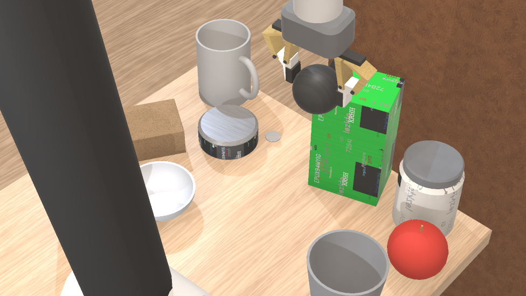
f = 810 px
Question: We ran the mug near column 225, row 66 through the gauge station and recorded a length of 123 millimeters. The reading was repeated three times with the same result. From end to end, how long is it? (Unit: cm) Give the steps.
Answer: Actual size = 12.3 cm (your figure)
There's nothing to calculate: the length is 12.3 cm.
